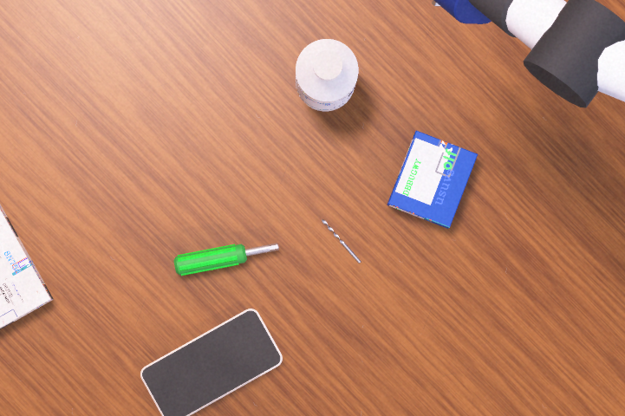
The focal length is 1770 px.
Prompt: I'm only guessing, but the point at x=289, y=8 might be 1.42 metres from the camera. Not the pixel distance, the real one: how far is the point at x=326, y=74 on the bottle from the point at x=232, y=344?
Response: approx 0.33 metres

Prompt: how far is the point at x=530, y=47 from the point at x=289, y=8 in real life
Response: About 0.54 metres apart.

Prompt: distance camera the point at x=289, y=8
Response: Somewhere near 1.94 metres.

